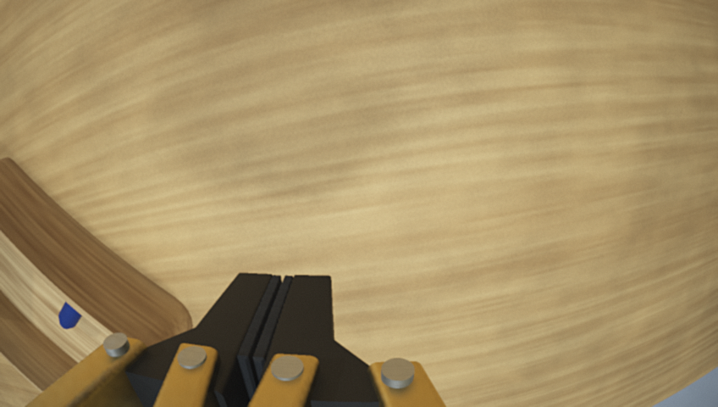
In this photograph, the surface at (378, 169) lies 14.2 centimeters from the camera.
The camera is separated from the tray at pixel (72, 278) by 12.5 centimeters.
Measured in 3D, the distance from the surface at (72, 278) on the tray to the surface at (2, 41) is 15.6 centimeters.
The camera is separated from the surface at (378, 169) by 14.2 centimeters.
